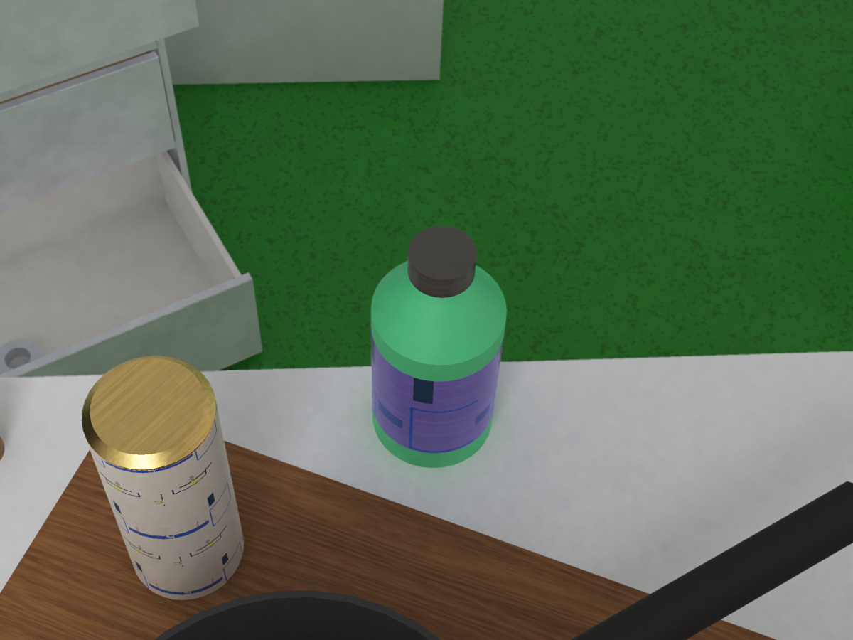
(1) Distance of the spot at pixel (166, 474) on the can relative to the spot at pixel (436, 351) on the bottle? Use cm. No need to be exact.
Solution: About 13 cm
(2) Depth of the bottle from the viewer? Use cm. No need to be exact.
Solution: About 57 cm
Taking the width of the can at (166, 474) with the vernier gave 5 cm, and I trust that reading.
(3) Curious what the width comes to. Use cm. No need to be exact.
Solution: 5 cm
